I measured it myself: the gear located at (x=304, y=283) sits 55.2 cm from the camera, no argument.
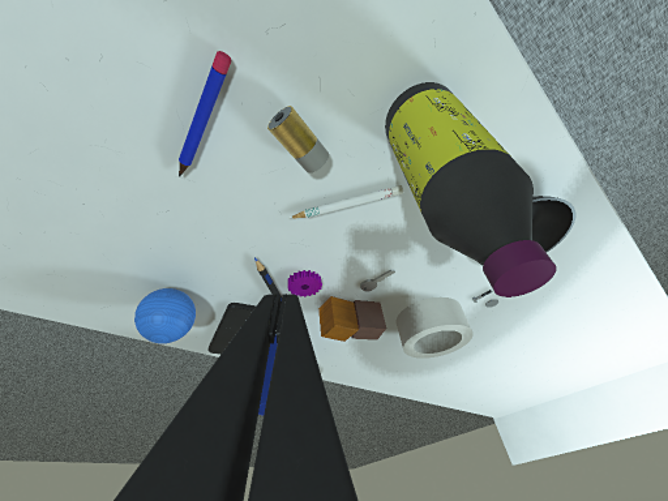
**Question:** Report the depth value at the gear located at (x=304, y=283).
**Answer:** 55.2 cm

